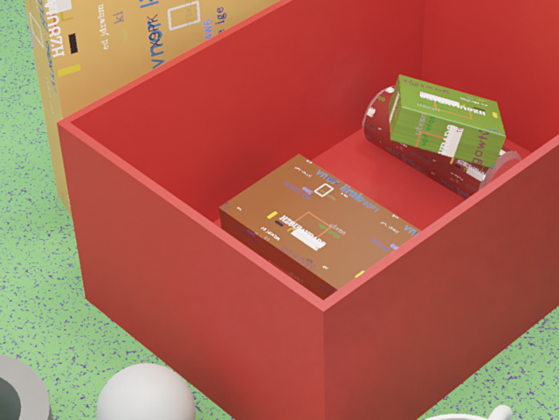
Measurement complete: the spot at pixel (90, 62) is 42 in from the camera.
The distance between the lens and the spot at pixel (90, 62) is 42 in.
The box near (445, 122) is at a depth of 42.7 in.
